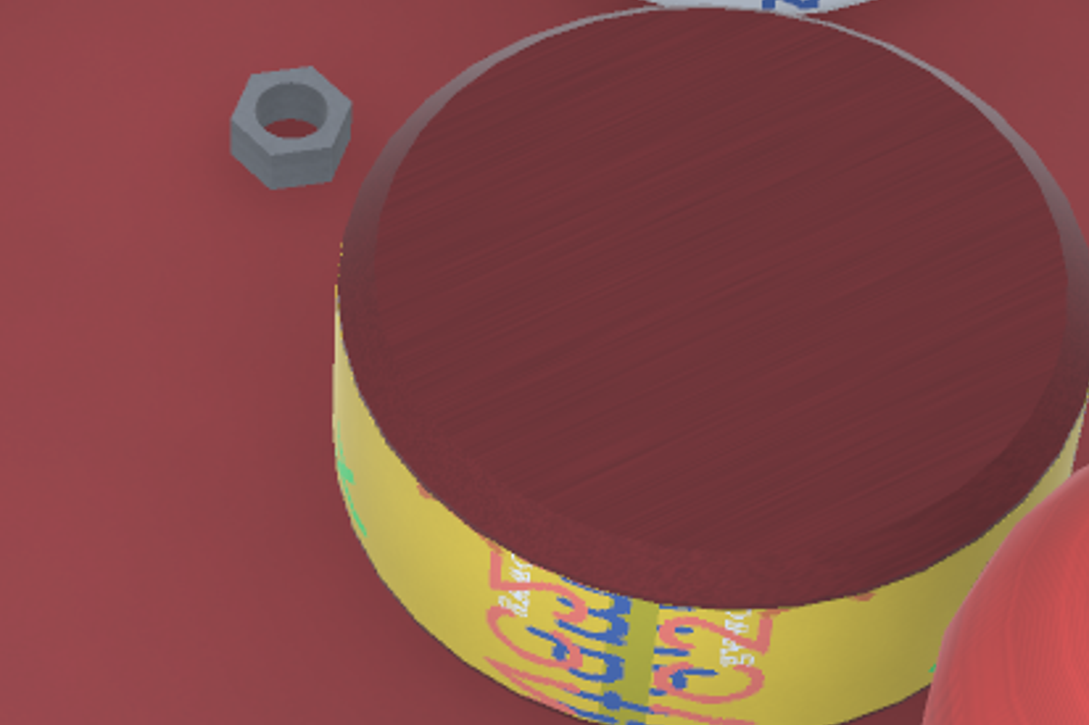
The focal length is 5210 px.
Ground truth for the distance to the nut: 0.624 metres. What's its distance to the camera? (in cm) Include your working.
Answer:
Depth ≈ 62.4 cm (given)
There's nothing to calculate: the depth is 62.4 cm.
